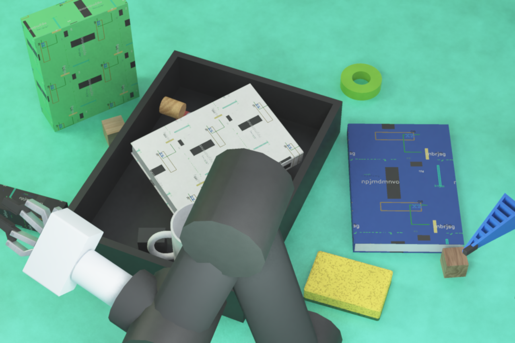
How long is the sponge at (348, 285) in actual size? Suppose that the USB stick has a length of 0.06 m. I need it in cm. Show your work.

Distance ≈ 157.7 cm
Endpoints: (309, 274), (386, 296)
Size in pixels = sqrt((386 - 309)^2 + (296 - 274)^2) = 80 px
Focal length ≈ 1090 px
Actual size = distance * size in pixels / focal length = 157.7 * 80 / 1090 = 11.6 cm
